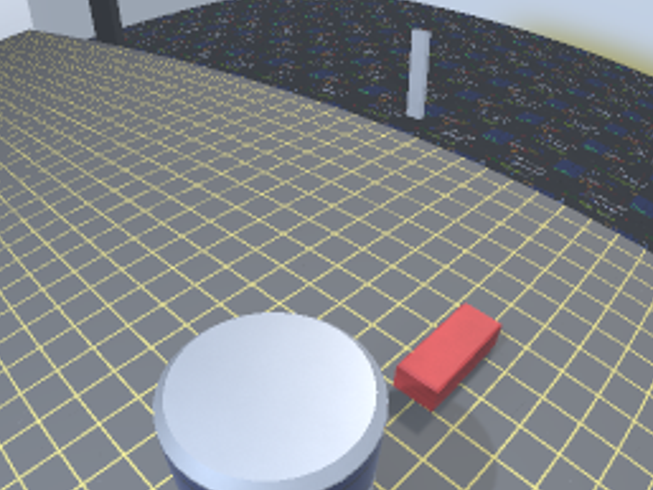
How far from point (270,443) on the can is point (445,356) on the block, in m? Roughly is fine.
0.17
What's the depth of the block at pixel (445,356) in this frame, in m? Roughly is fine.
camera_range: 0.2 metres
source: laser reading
0.2
